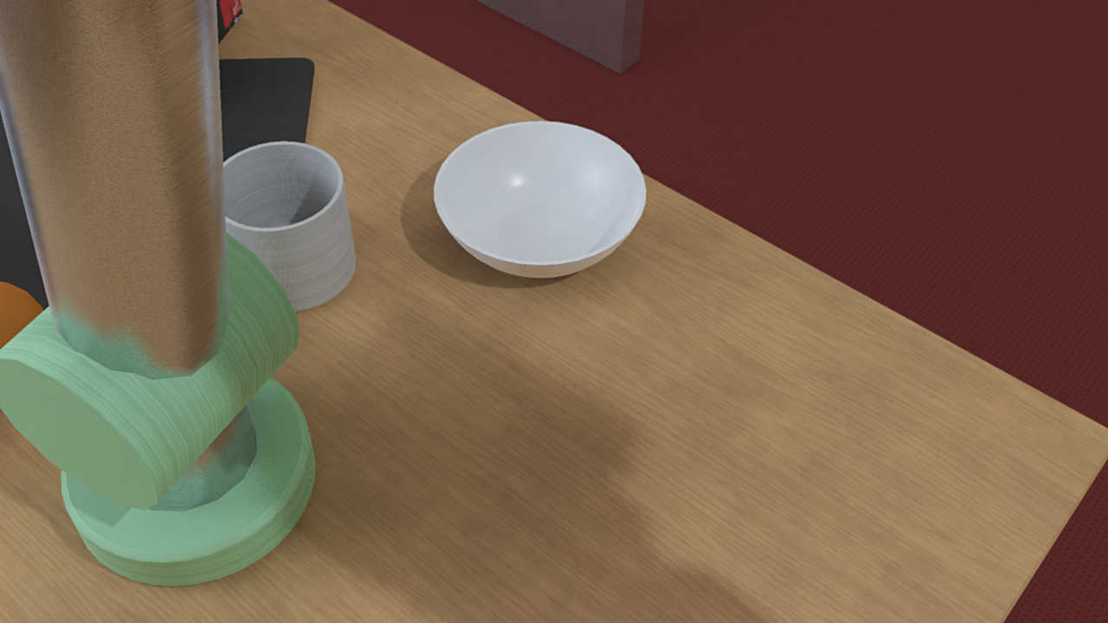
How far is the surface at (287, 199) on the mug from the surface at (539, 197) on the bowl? about 18.6 cm
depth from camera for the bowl about 89 cm
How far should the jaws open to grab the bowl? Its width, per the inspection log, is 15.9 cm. 15.9 cm
